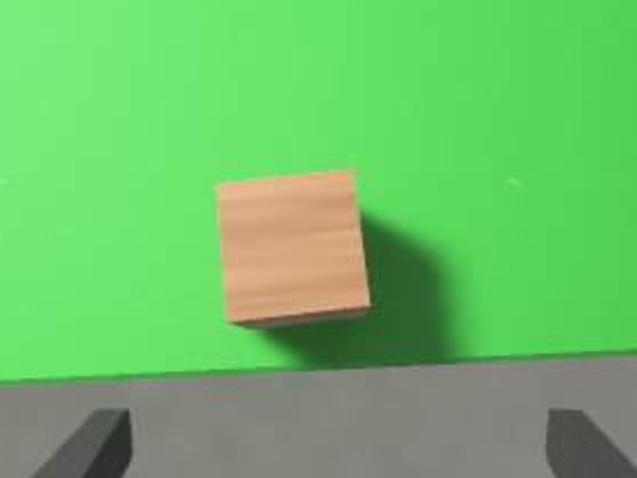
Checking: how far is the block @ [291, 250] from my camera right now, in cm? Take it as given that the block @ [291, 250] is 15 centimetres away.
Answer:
15
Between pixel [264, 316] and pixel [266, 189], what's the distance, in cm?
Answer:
3
